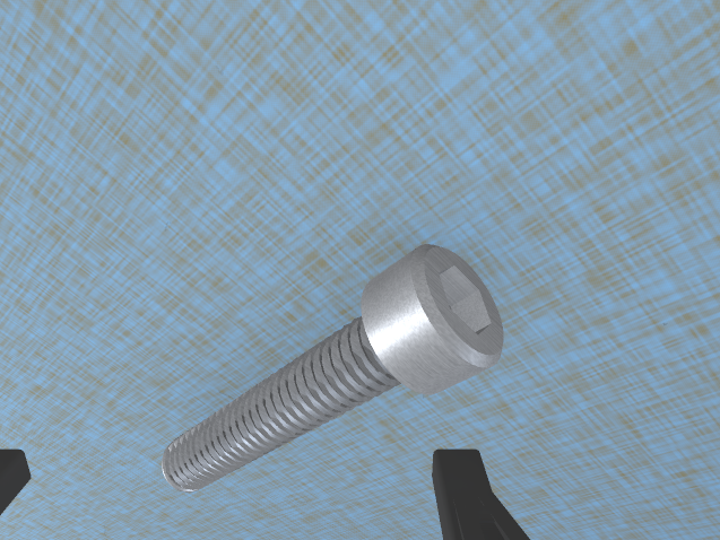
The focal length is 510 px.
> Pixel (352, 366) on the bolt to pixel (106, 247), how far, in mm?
Roughly 81 mm.
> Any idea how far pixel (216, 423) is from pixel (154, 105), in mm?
Close to 93 mm.
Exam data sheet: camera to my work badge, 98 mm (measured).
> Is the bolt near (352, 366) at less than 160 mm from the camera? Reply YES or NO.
YES
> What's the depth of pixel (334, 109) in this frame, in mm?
Maybe 109 mm.
